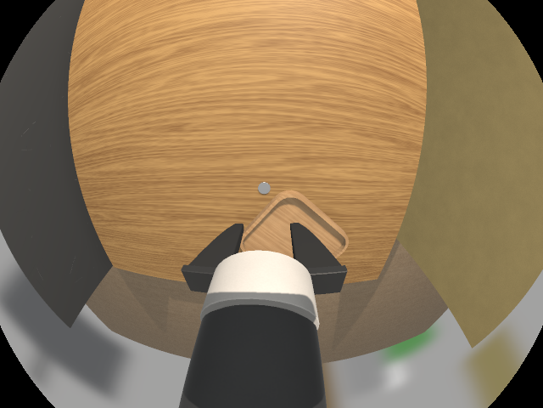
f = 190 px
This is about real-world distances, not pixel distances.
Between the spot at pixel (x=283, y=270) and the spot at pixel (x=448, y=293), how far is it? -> around 58.1 cm
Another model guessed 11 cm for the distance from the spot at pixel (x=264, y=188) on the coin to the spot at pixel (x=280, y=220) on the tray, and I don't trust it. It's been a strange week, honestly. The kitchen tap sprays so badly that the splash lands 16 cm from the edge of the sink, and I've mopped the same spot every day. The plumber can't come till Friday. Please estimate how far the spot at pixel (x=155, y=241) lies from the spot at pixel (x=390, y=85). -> around 56.7 cm
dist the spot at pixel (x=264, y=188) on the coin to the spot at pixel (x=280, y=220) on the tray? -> around 6.8 cm
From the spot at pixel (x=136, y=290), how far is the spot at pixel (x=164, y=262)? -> around 226 cm
